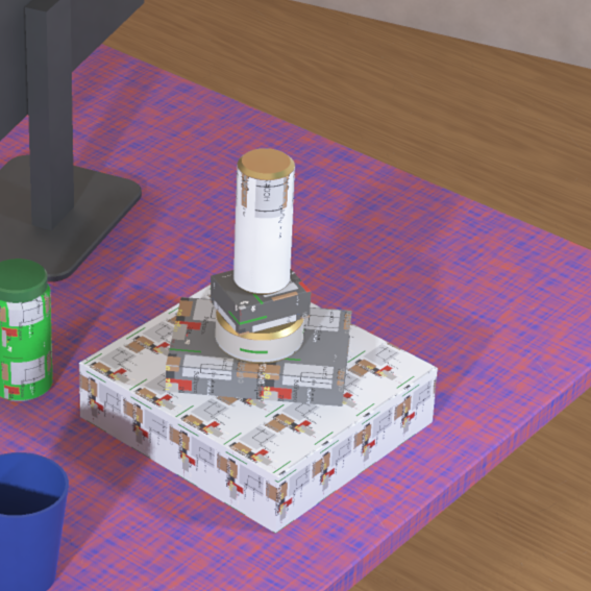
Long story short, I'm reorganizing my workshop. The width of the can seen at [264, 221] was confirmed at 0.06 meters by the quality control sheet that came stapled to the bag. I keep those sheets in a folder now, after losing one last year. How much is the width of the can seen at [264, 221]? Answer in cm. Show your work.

Actual span = 6.0 cm, as given
So the width is 6.0 cm.
